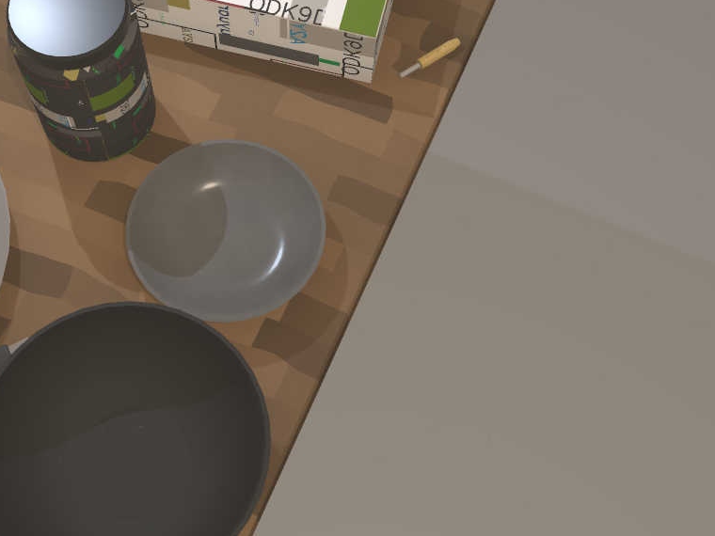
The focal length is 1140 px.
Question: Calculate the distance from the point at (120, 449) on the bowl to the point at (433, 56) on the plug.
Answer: about 369 mm

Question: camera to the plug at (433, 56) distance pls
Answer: about 861 mm

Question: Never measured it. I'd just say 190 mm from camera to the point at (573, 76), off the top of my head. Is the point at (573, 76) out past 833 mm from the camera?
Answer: yep

